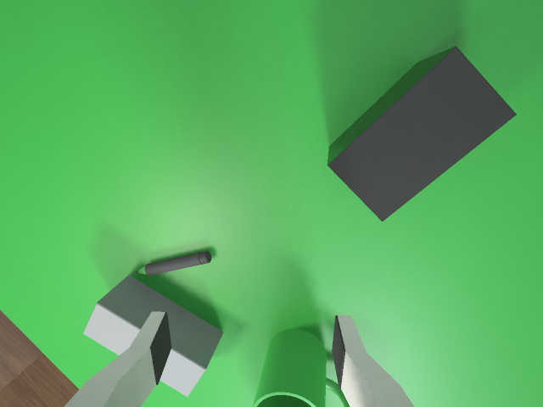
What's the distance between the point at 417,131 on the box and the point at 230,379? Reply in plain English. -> About 36 cm apart.
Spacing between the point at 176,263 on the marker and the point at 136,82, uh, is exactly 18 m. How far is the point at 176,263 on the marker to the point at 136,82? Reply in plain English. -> About 18 cm, going by the photo. Is 18 m a typo?
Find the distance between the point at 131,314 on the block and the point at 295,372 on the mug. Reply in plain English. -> It comes to 17 cm.
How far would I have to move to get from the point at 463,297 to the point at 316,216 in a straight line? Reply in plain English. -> Around 16 cm.
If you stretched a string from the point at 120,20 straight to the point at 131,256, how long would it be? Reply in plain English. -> Somewhere around 24 cm.
